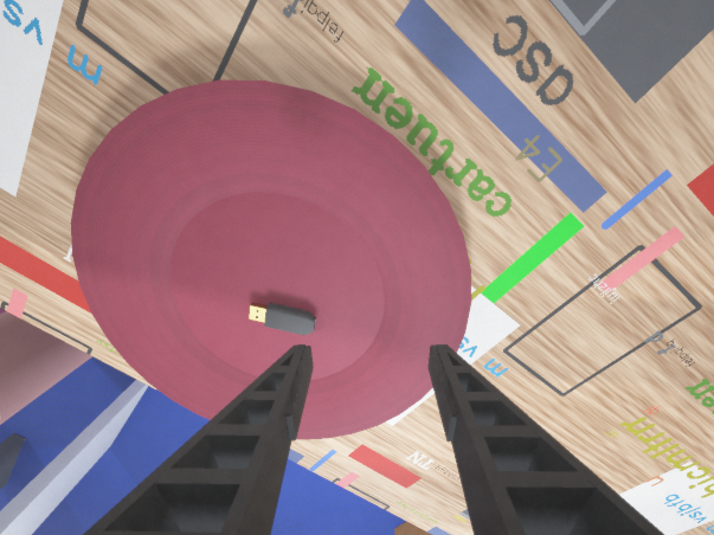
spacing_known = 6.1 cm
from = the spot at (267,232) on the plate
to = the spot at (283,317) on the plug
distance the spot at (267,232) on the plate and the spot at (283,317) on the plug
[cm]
Using the given value, 6.1 cm.
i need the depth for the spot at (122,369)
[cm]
25.1 cm from the camera.
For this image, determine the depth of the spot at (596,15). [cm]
It's 13 cm away.
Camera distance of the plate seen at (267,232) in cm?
18.4 cm from the camera.
